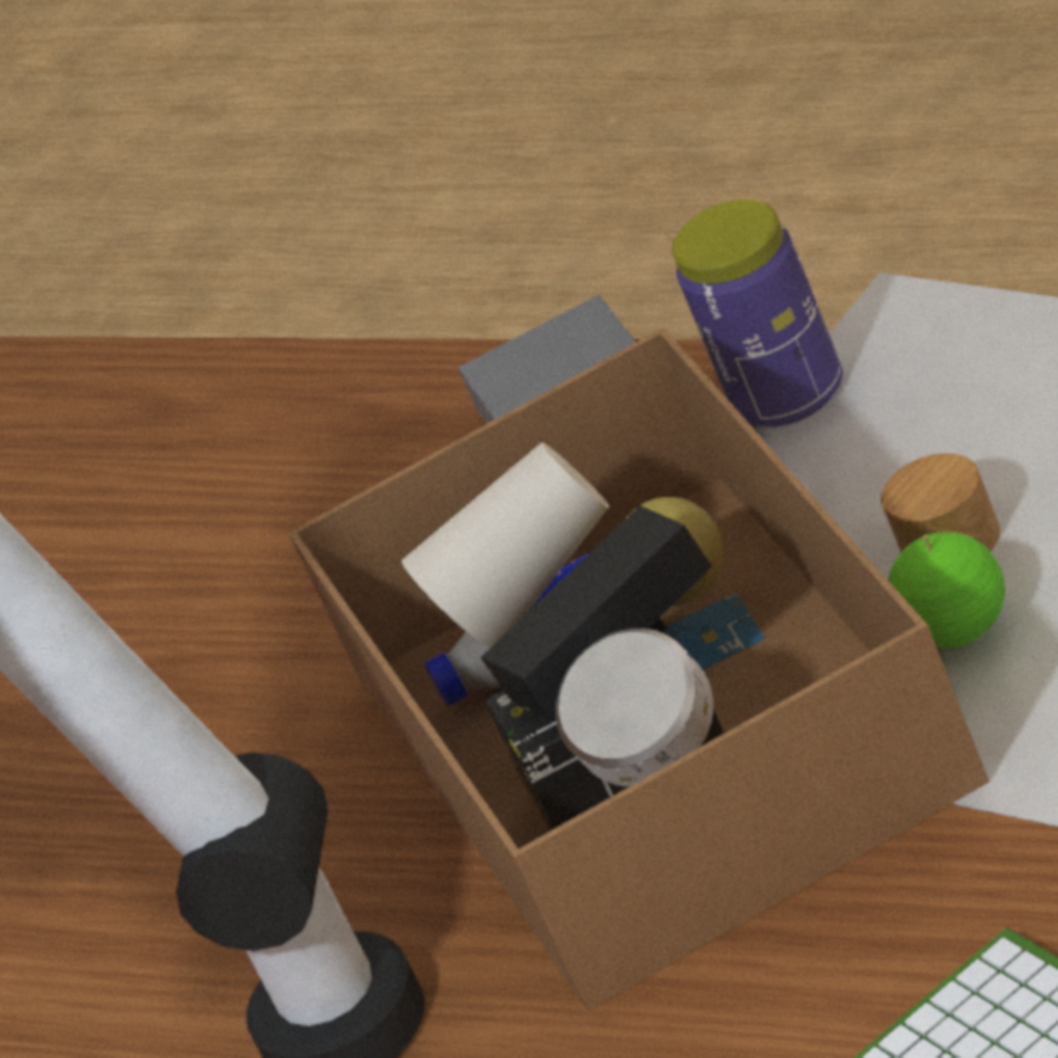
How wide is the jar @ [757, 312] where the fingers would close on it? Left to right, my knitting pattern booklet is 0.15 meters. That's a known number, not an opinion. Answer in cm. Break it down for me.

Depth: about 315.0 cm
Edges: (701, 335), (812, 290)
Apparent size = sqrt((812 - 701)^2 + (335 - 290)^2) = 120 px
Focal length: about 5100 px
Actual size = depth * apparent size / focal length = 315.0 * 120 / 5100 = 7.4 cm
